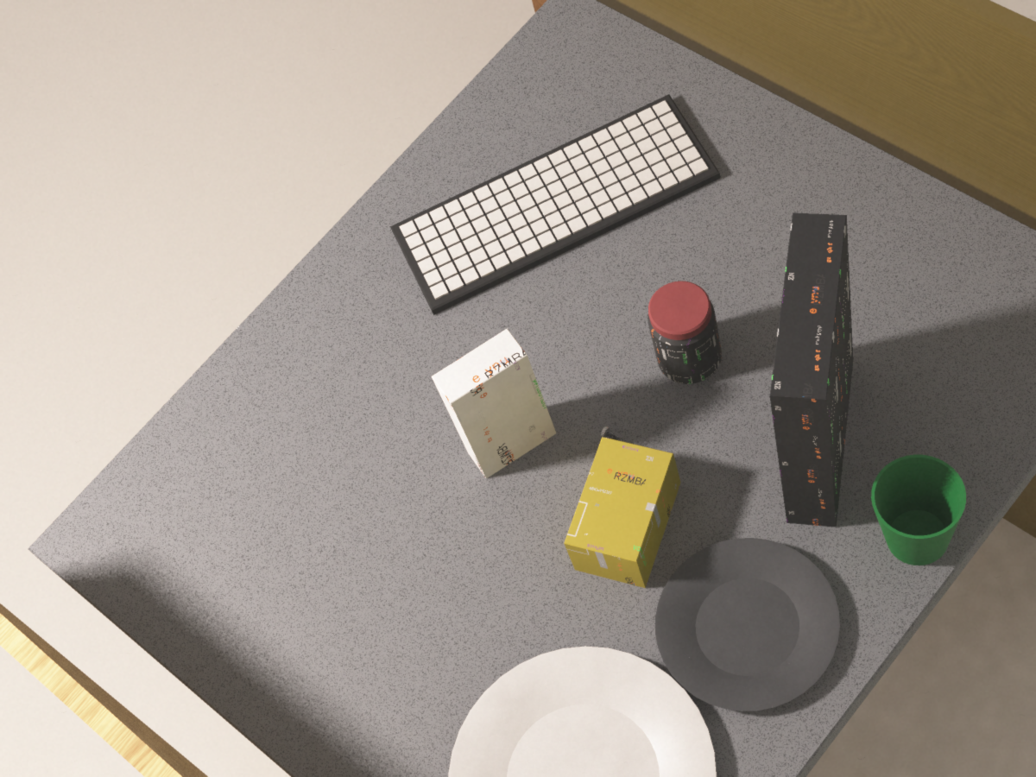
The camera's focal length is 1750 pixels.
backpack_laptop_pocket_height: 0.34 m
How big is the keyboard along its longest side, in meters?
0.36

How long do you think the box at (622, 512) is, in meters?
0.14

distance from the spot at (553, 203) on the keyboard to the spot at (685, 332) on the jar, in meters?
0.3

